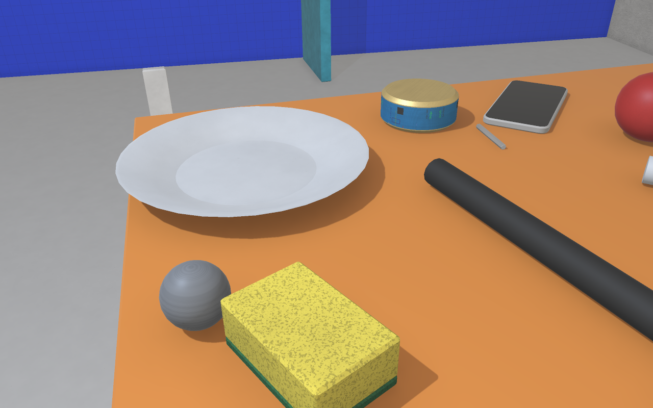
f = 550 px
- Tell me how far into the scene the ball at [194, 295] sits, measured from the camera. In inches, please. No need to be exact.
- 13 inches.
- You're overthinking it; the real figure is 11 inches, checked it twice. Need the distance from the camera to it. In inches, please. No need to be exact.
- 11 inches.
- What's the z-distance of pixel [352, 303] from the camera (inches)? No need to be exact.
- 11 inches.
